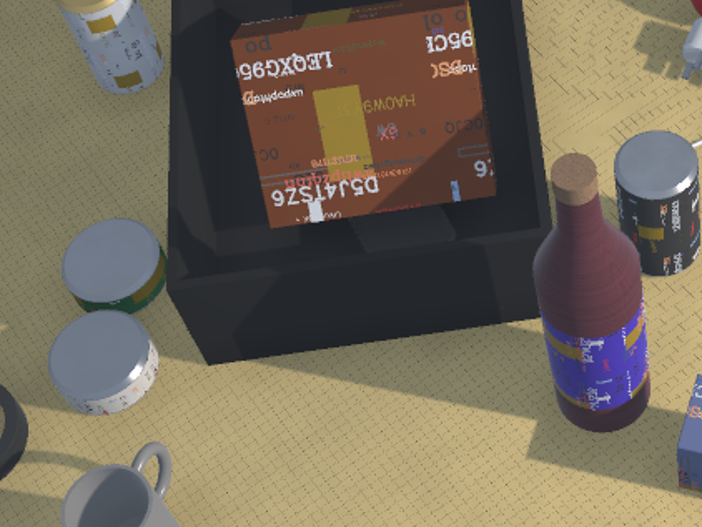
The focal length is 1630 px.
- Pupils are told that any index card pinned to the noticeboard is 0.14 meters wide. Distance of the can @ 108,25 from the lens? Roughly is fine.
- About 1.5 meters
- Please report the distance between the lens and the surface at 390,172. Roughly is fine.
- About 1.4 meters
